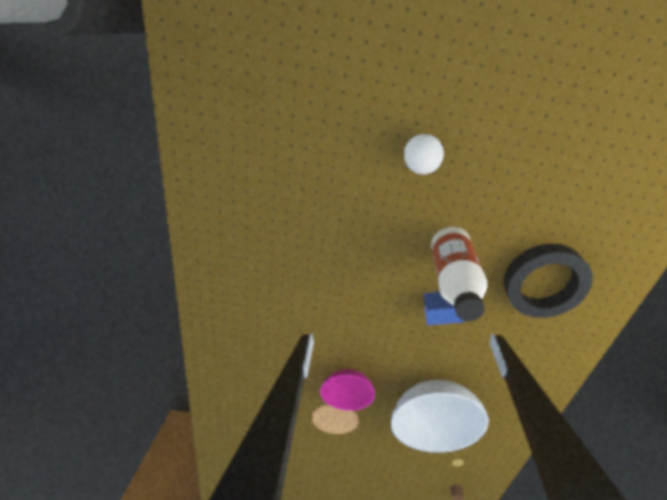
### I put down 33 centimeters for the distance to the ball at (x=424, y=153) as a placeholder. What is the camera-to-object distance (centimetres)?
39 centimeters.

